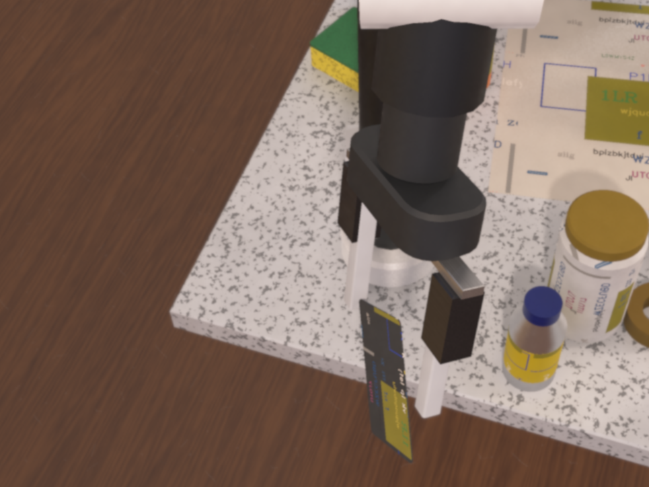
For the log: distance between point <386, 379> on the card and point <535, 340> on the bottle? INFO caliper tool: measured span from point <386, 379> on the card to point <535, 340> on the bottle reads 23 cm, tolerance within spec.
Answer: 23 cm
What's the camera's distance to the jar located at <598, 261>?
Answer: 73 cm
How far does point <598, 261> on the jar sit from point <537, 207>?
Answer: 17 cm
